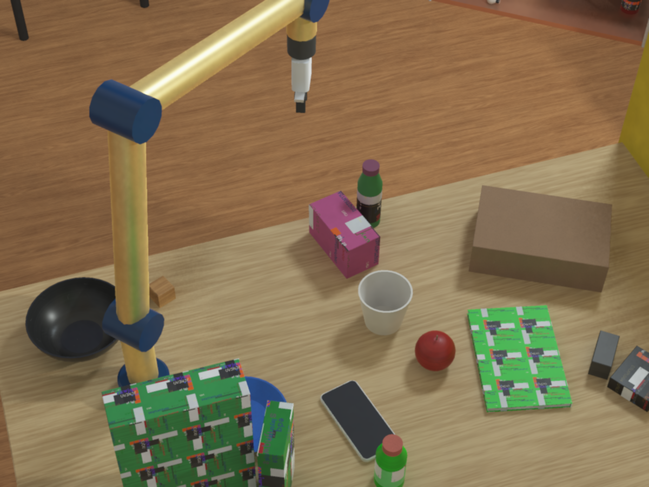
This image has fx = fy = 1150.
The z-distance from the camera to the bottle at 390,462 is 1.7 m.
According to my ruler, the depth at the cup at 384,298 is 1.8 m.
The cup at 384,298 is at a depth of 1.8 m.
